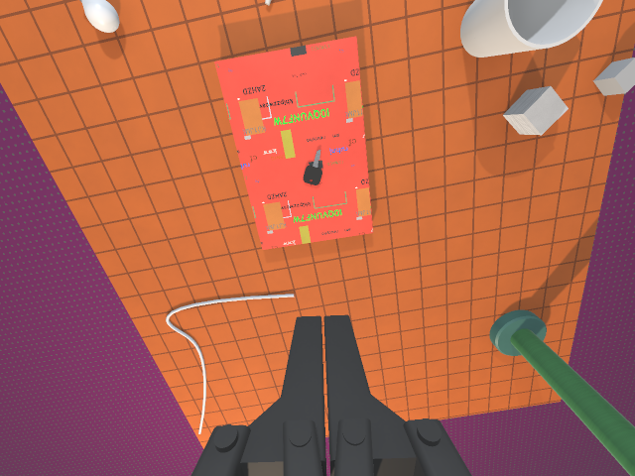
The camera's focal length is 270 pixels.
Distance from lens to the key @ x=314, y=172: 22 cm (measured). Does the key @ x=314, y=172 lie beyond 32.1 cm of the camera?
No
